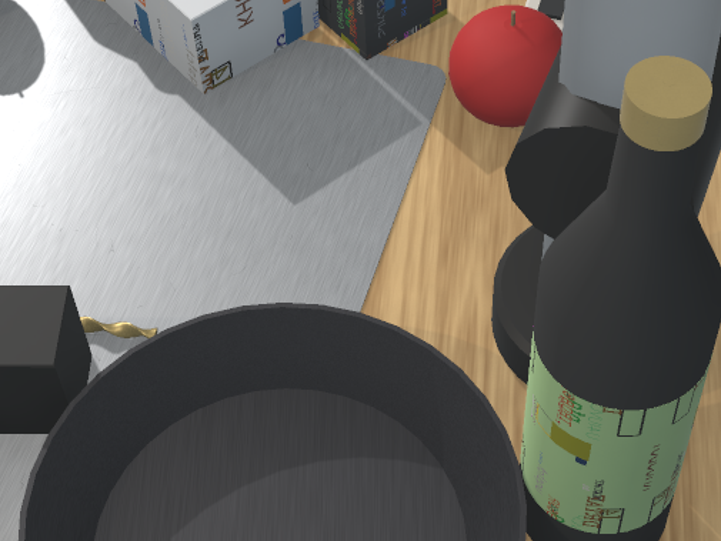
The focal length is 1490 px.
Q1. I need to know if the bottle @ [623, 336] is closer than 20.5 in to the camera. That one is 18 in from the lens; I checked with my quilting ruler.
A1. Yes

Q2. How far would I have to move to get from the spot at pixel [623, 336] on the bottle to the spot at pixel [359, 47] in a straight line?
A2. About 12.9 in

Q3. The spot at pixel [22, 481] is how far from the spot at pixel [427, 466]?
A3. About 6.5 in

